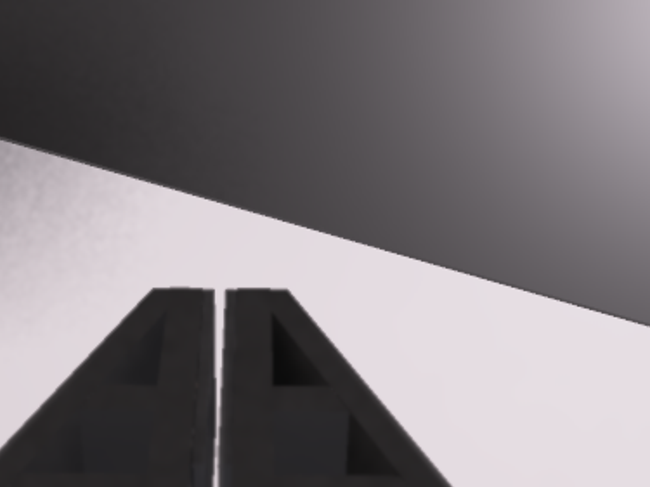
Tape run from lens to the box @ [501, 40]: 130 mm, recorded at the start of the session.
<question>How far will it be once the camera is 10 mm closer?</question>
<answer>120 mm</answer>
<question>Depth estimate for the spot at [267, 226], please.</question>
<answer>161 mm</answer>
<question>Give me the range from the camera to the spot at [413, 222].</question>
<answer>137 mm</answer>
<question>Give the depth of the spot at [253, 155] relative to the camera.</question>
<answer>133 mm</answer>
